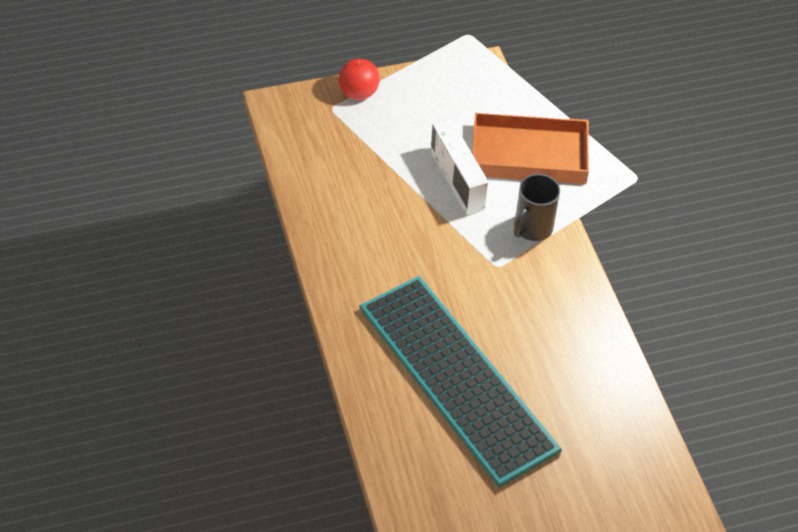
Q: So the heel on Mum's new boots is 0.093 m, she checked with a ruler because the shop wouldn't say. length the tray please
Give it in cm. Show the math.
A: Depth ≈ 289.1 cm
Edge pixels: (473, 144), (589, 152)
Span in pixels = sqrt((589 - 473)^2 + (152 - 144)^2) = 116 px
Focal length ≈ 1460 px
True span = depth * span in pixels / focal length = 289.1 * 116 / 1460 = 23.0 cm
